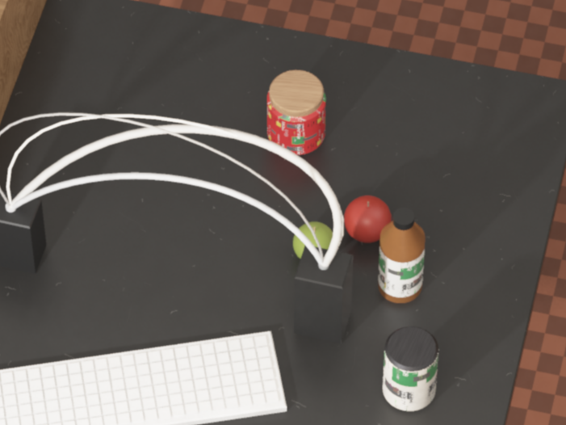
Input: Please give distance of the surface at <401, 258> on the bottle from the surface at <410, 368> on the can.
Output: About 0.18 meters, straight-line.
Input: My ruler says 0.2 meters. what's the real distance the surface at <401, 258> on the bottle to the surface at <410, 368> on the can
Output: I get 0.2 meters.
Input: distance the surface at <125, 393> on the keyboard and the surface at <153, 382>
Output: It comes to 0.05 meters.
